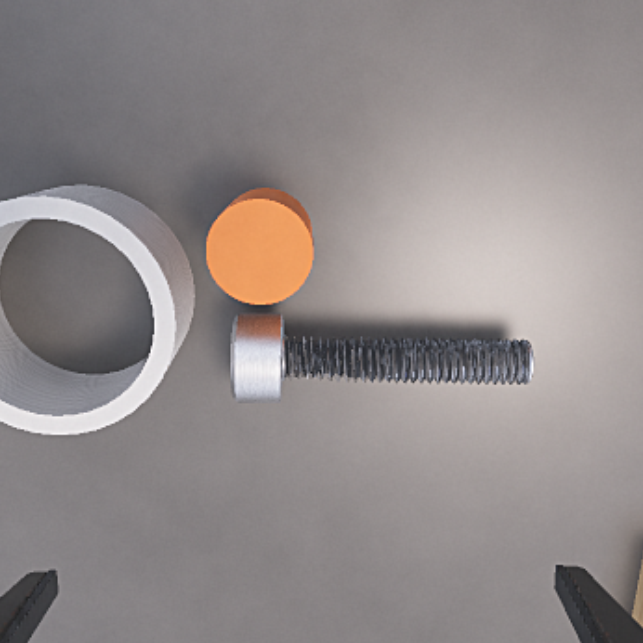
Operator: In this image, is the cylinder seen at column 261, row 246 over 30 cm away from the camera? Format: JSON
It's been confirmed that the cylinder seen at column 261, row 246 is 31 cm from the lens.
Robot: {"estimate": true}
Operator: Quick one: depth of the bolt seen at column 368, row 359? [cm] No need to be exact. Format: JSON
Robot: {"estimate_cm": 35}
